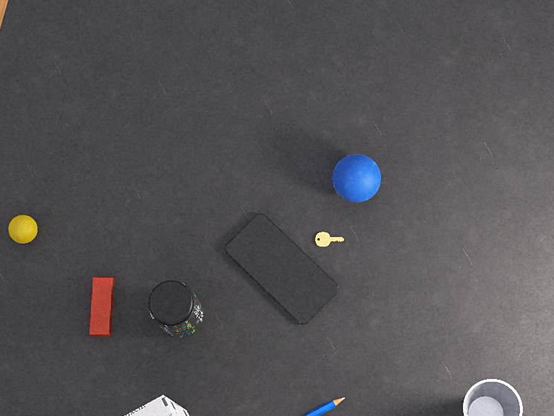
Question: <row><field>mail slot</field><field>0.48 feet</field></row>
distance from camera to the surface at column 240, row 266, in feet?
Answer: approximately 5.6 feet

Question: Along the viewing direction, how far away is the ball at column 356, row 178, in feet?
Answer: approximately 5.4 feet

